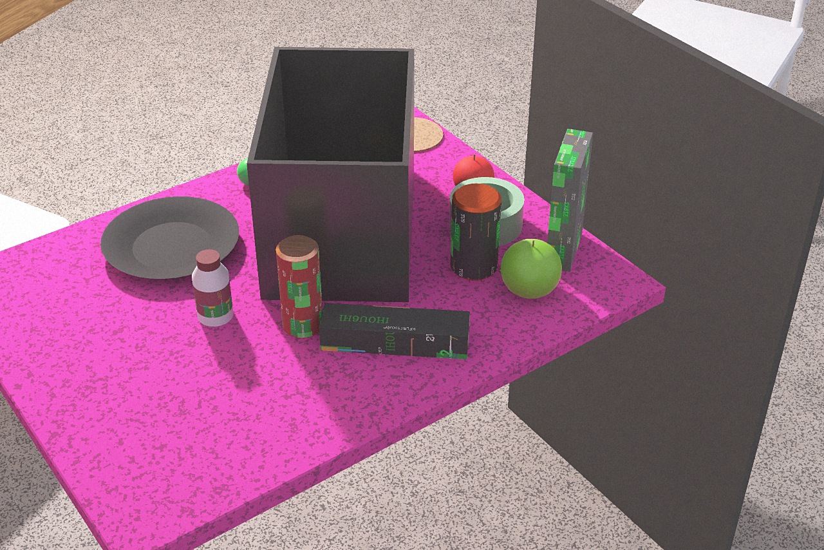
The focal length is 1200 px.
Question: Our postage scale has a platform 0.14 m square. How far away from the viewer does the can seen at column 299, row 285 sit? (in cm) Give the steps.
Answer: Actual span ≈ 5.2 cm
Edges: (279, 287), (320, 285)
Span in the image = sqrt((320 - 279)^2 + (287 - 285)^2) = 41 px
Depth = focal length * actual span / span in the image = 1200 * 5.2 / 41 = 152.2 cm
